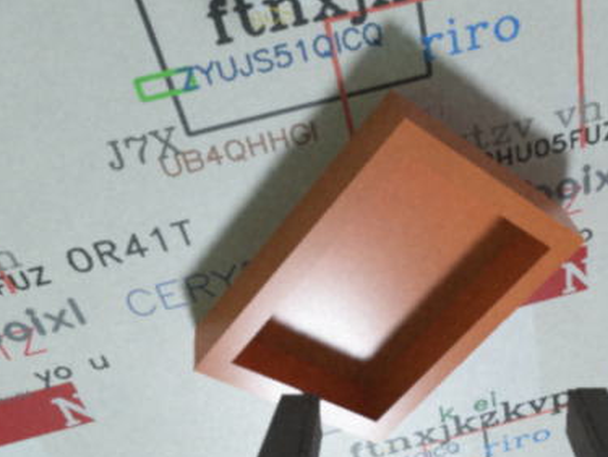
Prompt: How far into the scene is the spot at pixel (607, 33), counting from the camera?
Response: 7.9 in

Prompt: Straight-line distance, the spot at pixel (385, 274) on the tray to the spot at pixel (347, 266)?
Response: 0.5 in

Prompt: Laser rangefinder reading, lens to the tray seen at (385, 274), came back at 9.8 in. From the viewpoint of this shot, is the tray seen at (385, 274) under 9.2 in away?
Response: no

